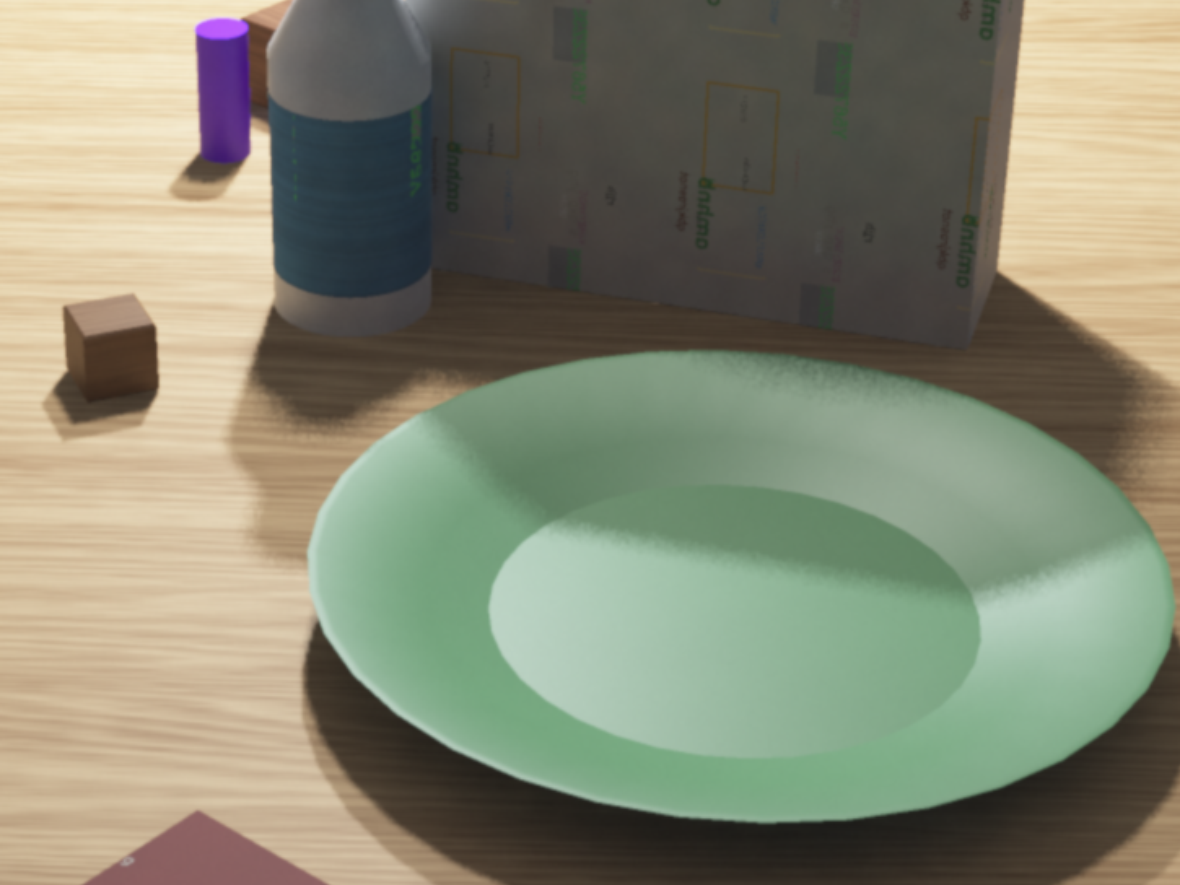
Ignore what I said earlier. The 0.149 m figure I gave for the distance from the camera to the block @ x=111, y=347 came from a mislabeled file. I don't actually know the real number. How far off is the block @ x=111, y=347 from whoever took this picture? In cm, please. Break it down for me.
Actual span ≈ 3.1 cm
Opposite edges: (66, 355), (157, 339)
Apparent span = sqrt((157 - 66)^2 + (355 - 339)^2) = 92 px
Focal length ≈ 3110 px
Depth = focal length * actual span / apparent span = 3110 * 3.1 / 92 = 104.8 cm
